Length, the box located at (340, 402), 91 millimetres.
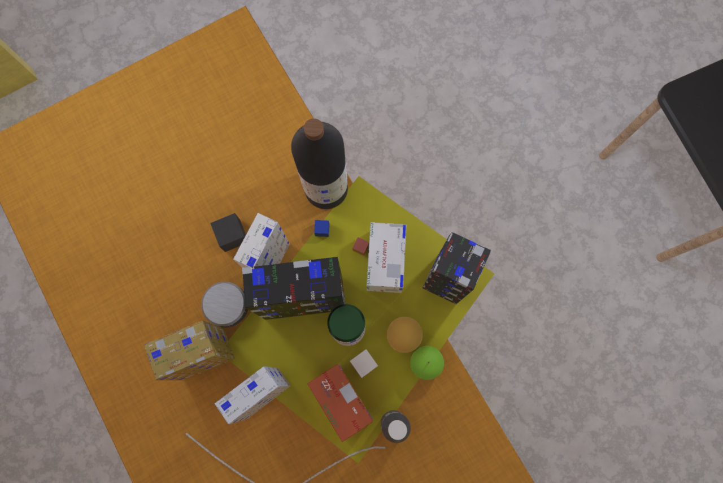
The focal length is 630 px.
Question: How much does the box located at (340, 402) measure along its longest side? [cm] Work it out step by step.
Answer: Actual size = 9.1 cm (from the question)
Answer: 9.1 cm
